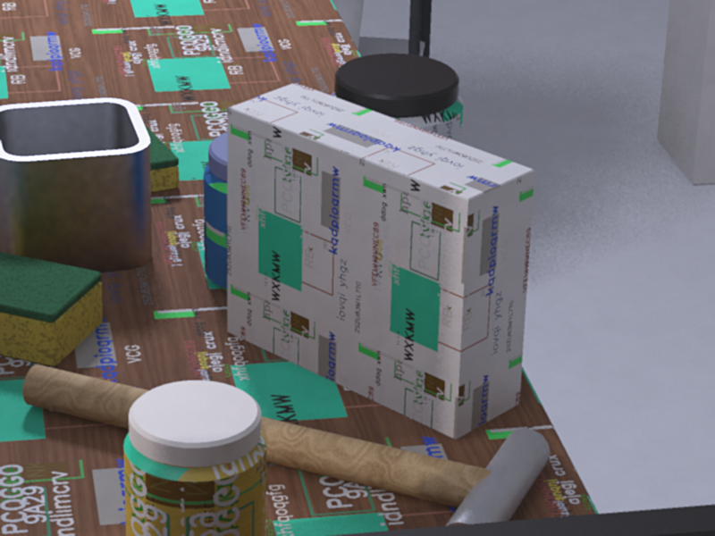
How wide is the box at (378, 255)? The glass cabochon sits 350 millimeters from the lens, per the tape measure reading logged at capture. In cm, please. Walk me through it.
Distance from the camera ≈ 134.3 cm
Opposite edges: (227, 207), (524, 315)
Size in pixels = √((524 - 227)² + (315 - 207)²) = 316 px
Focal length ≈ 2180 px
Physical size = distance from the camera · size in pixels / focal length = 134.3 · 316 / 2180 = 19.5 cm
